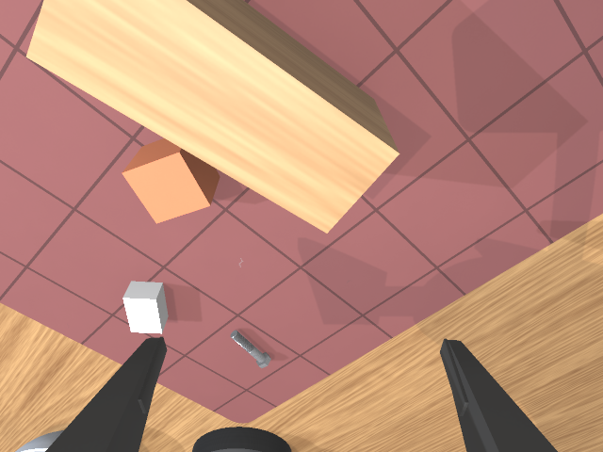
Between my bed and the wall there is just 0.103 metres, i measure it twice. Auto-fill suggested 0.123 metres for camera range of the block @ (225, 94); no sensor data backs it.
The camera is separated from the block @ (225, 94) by 0.132 metres.
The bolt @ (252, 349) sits 0.283 metres from the camera.
